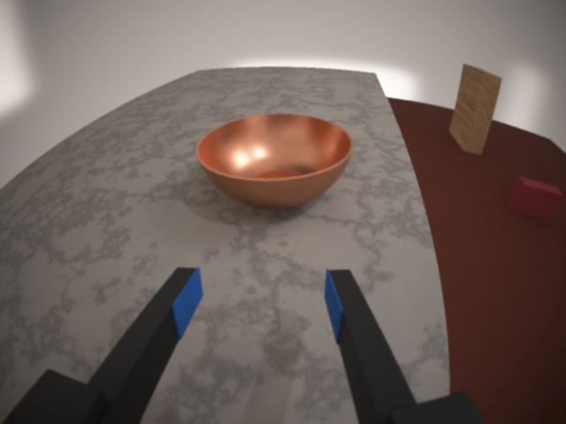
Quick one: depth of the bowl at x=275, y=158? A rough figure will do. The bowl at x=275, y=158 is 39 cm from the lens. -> Based on your figure, 39 cm.
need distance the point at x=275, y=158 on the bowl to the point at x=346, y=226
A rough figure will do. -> Straight line: 16 cm.
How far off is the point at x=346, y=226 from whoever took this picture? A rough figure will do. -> The camera is 29 cm from the point at x=346, y=226.
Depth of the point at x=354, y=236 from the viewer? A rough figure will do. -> It's 28 cm away.
